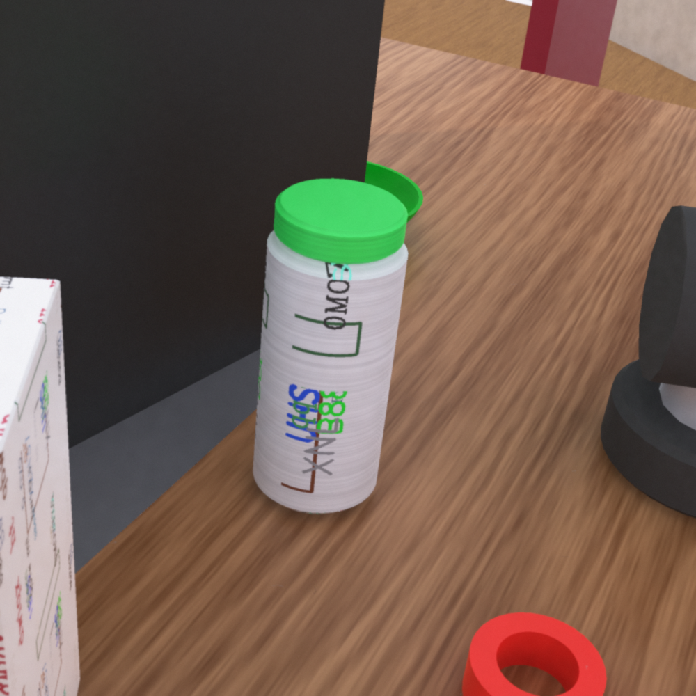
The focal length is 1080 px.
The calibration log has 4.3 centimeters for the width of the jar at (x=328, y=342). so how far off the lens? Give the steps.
Physical span ≈ 4.3 cm (from the question)
Opposite edges: (261, 342), (394, 350)
Apparent span = √((394 − 261)² + (350 − 342)²) = 133 px
Depth = focal length × physical span ÷ apparent span = 1080 × 4.3 ÷ 133 = 34.9 cm
